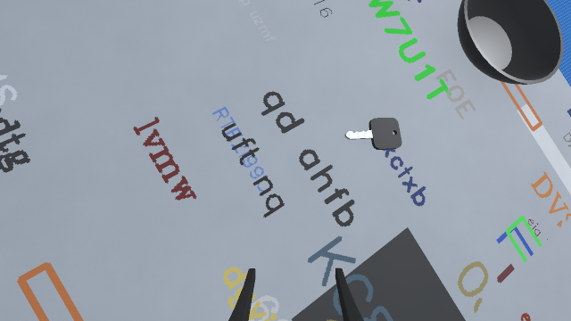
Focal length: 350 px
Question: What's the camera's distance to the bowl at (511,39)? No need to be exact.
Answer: around 34 cm

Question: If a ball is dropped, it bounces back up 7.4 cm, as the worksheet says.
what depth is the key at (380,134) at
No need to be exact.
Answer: around 28 cm

